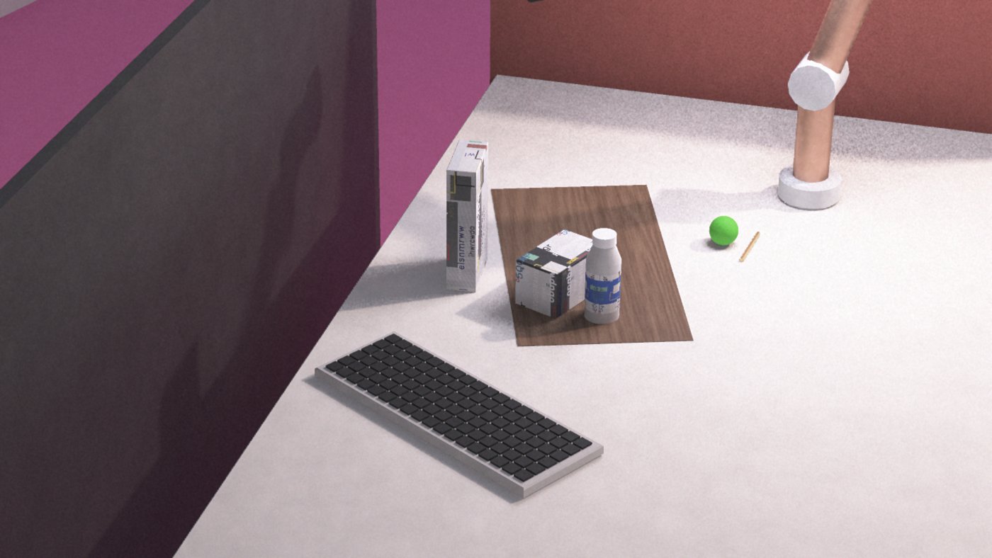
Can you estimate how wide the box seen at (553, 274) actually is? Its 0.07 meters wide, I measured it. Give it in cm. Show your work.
Physical size = 7.0 cm, as given
So the width is 7.0 cm.
